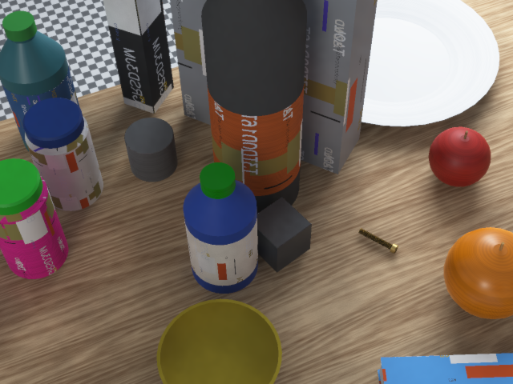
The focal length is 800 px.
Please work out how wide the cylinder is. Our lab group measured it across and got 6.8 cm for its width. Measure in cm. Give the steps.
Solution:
Physical size ≈ 6.8 cm (from the question)
There's nothing to calculate: the width is 6.8 cm.
